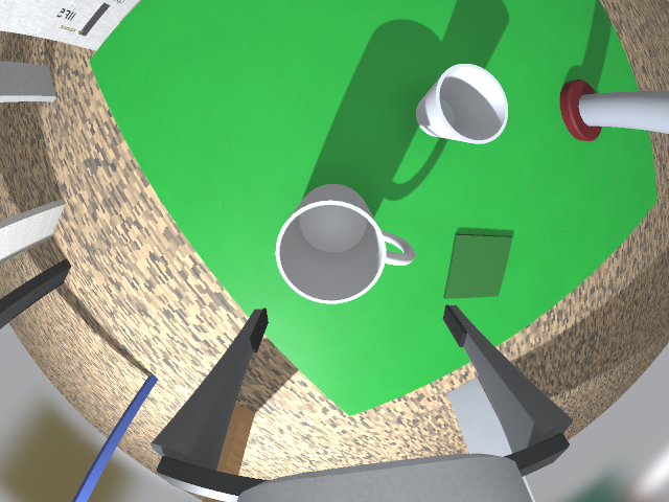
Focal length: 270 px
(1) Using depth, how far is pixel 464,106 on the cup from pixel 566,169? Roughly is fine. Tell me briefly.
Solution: Just about 0.2 m.
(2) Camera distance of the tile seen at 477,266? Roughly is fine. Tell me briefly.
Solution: Roughly 0.31 m from the viewpoint.
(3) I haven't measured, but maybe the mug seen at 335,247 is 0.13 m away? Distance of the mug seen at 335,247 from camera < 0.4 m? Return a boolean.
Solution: True
